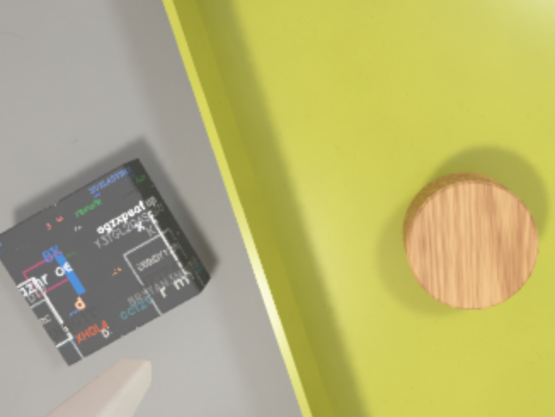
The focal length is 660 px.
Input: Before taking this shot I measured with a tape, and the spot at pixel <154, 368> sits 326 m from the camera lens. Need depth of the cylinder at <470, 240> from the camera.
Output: 267 mm
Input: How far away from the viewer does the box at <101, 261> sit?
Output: 294 mm
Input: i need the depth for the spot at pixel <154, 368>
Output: It looks closer to 326 mm, so I'd double-check that 326 m.
